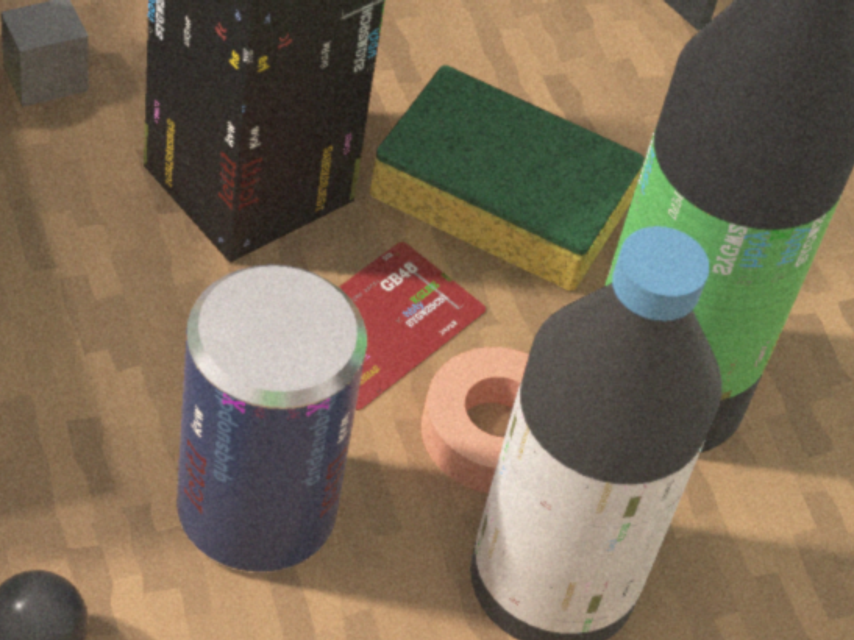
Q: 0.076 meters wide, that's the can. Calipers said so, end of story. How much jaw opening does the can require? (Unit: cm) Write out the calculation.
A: True span = 7.6 cm (your figure)
Answer: 7.6 cm
